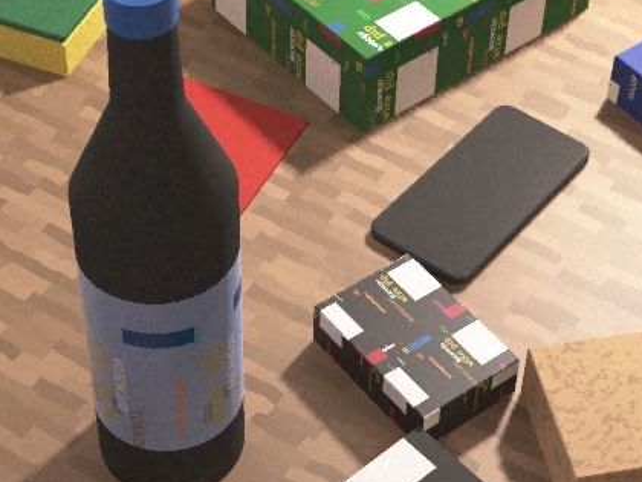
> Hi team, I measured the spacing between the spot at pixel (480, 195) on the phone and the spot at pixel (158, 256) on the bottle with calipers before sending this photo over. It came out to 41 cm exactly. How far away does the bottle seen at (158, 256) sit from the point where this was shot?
92.3 cm
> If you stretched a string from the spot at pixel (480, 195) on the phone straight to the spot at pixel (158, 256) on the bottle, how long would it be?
41 cm
